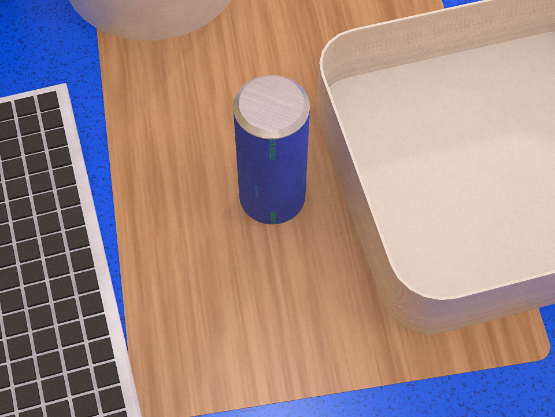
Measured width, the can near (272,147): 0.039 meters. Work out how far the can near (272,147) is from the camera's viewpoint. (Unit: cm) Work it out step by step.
Actual span ≈ 3.9 cm (from the question)
Endpoints: (236, 149), (307, 149)
Span in the image = 307 − 236 = 71 px
Focal length ≈ 990 px
Distance = focal length × actual span / span in the image = 990 × 3.9 / 71 = 54.4 cm
